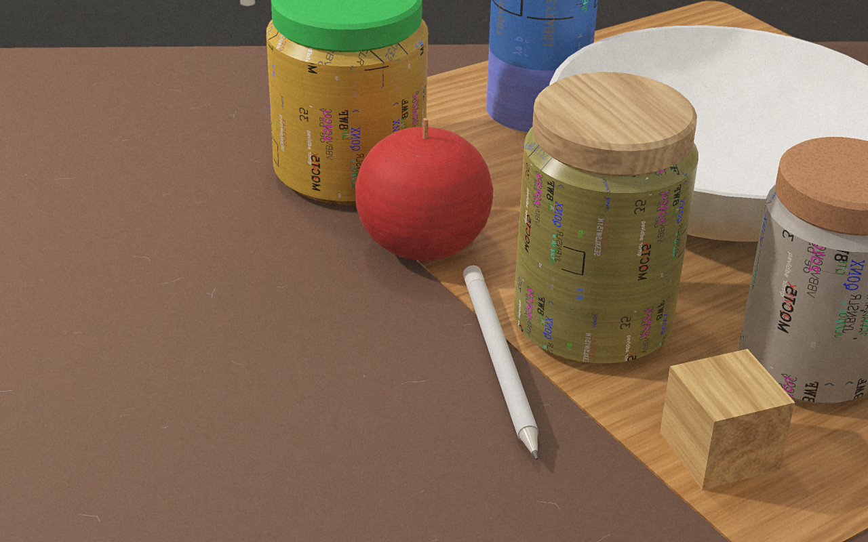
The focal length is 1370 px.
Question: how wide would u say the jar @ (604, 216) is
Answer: Maybe 2.9 inches.

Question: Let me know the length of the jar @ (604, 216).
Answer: Somewhere around 5.1 inches.

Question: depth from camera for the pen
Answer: It's roughly 23.8 inches from the lens.

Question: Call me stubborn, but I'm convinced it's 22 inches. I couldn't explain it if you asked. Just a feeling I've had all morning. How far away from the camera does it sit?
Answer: Approximately 23.8 inches.

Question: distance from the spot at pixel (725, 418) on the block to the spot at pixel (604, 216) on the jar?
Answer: Somewhere around 3.8 inches.

